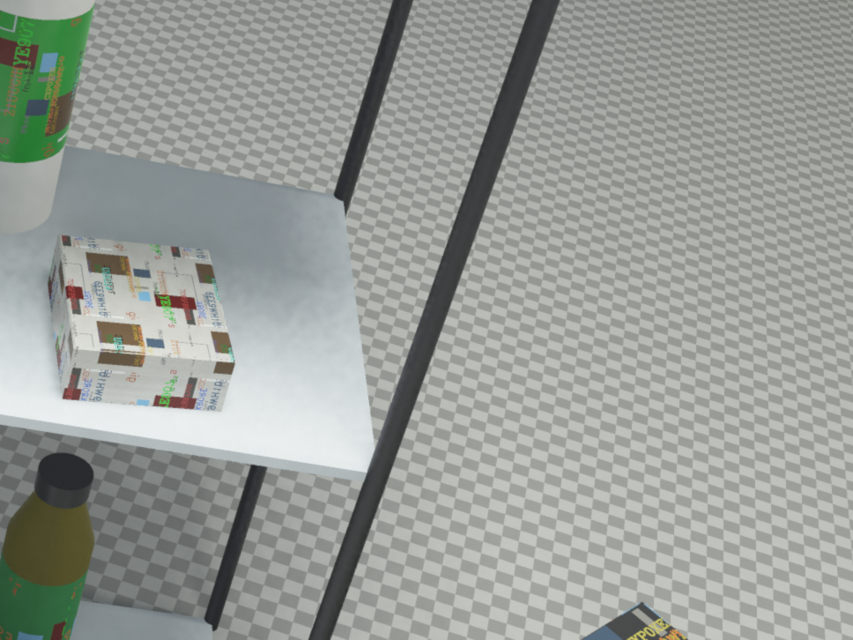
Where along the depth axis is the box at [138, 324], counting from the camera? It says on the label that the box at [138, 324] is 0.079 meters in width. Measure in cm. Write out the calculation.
Real size = 7.9 cm (as stated)
Edge pixels: (52, 316), (227, 330)
Size in pixels = sqrt((227 - 52)**2 + (330 - 316)**2) = 176 px
Focal length ~ 1960 px
Distance from the camera = focal length * real size / size in pixels = 1960 * 7.9 / 176 = 88.0 cm
